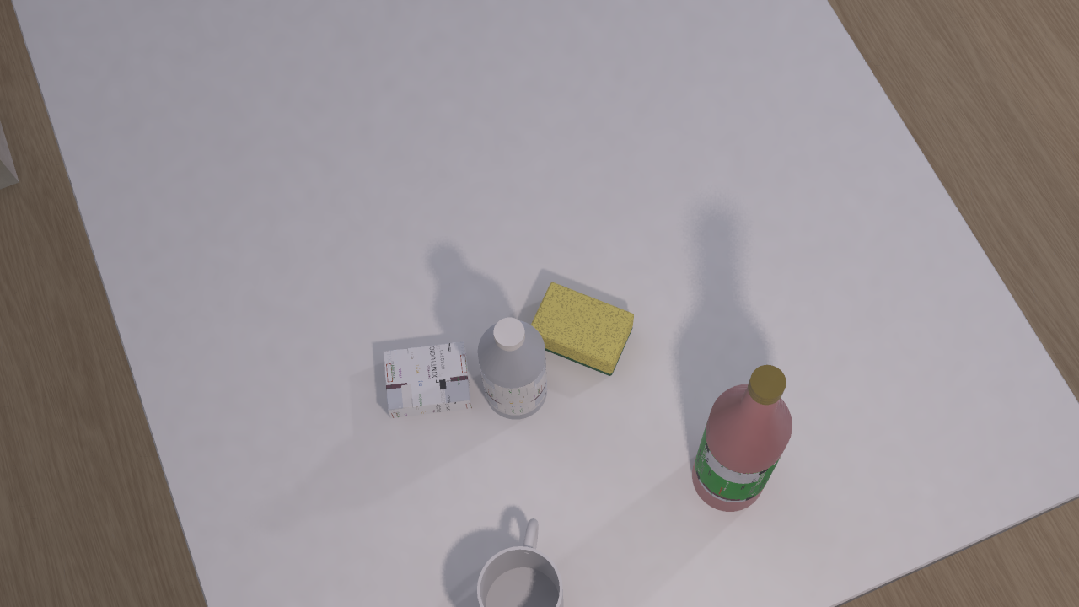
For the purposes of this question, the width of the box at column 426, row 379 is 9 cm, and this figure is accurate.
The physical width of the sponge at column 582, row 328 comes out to 7 cm.
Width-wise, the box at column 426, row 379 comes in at 9 cm.
